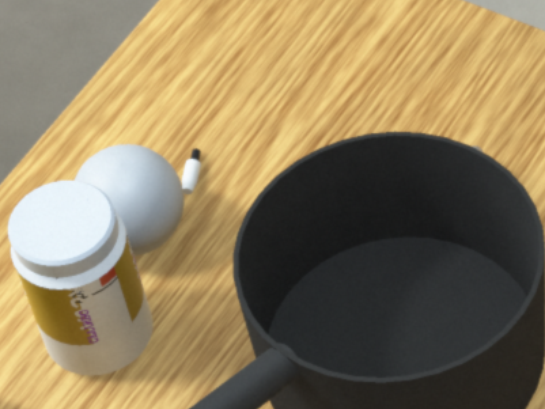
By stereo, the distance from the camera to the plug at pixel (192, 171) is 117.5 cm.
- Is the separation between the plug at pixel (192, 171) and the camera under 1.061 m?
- no
